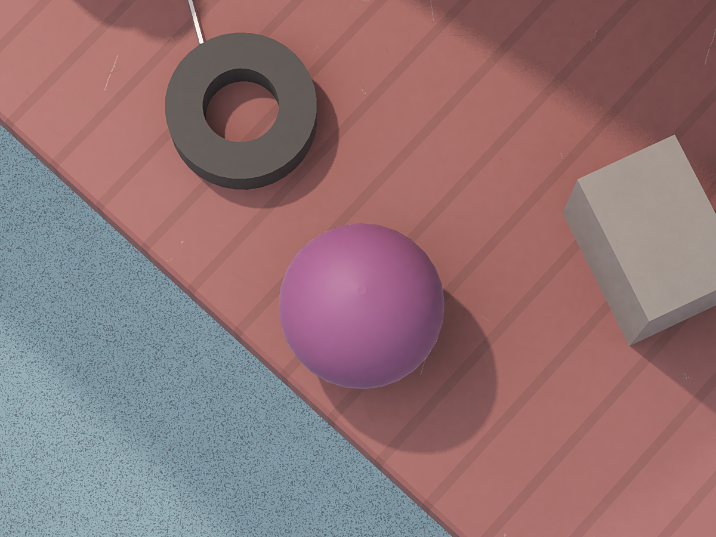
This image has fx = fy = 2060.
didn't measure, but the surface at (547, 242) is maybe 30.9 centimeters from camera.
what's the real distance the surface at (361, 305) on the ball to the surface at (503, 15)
16.6 centimeters
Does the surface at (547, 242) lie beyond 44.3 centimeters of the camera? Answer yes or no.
Yes
